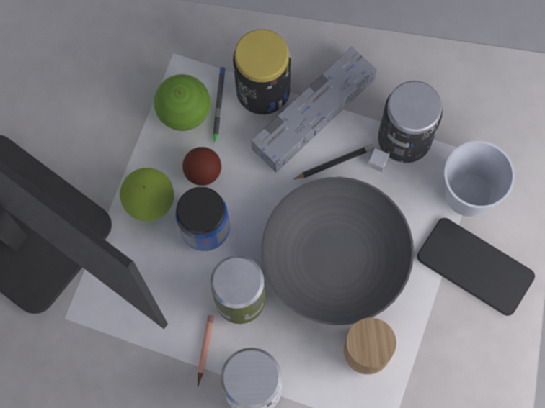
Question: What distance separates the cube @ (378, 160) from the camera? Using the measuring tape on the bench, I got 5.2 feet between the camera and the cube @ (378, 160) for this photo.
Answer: 5.2 feet

